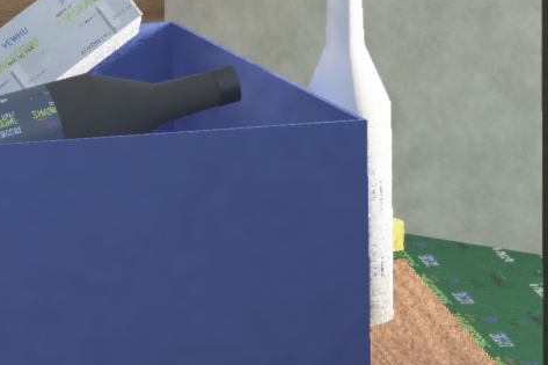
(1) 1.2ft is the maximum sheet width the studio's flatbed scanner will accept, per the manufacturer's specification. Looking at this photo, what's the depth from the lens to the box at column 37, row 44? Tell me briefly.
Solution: The depth of the box at column 37, row 44 is 8.8ft.
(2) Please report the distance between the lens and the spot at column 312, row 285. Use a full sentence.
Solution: Seen from the camera, the spot at column 312, row 285 lies at a depth of 8.3ft.
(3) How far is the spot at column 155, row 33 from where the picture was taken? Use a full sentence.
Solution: The scene depth at the spot at column 155, row 33 is 10.1ft.
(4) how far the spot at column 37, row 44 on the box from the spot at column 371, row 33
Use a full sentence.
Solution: The spot at column 37, row 44 on the box and the spot at column 371, row 33 are 12.1ft apart.
